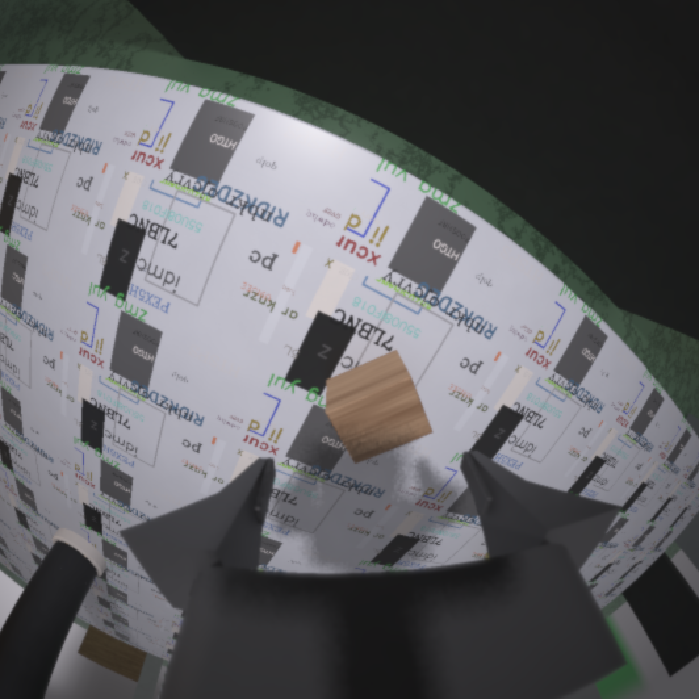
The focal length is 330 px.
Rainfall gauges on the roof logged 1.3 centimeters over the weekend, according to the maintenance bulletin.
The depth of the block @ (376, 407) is 18.2 centimeters.
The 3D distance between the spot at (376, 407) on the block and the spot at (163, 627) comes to 62.2 centimeters.
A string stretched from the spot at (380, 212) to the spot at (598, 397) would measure 25.6 centimeters.
